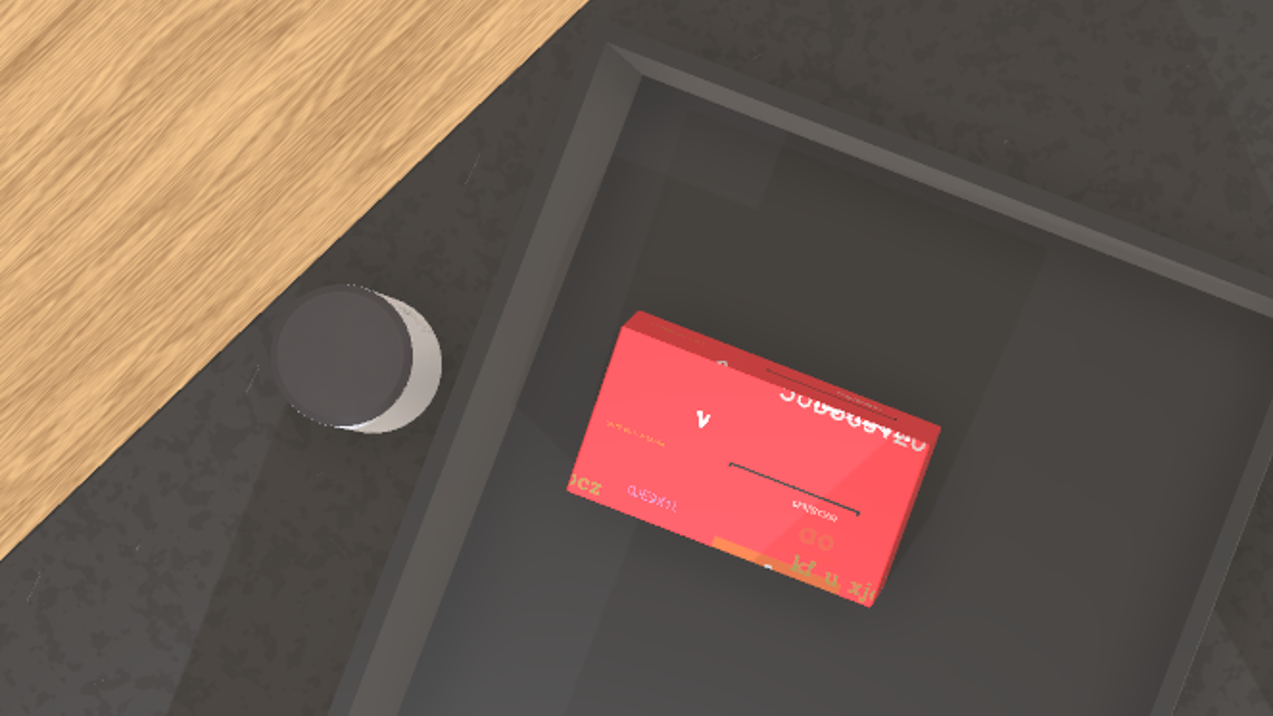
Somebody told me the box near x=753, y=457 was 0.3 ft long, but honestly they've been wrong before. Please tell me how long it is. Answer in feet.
0.6

